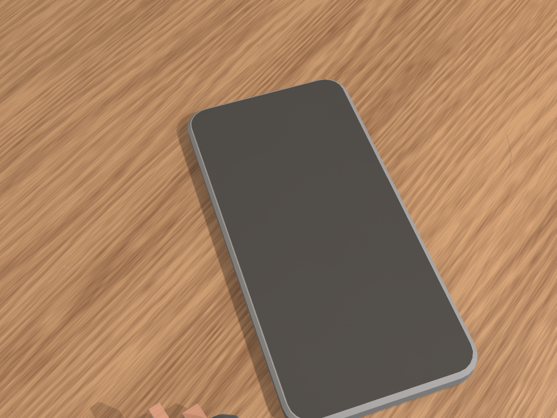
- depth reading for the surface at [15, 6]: 16.6 inches.
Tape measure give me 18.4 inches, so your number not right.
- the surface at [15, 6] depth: 18.4 inches.
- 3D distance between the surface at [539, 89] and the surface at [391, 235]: 5 inches.
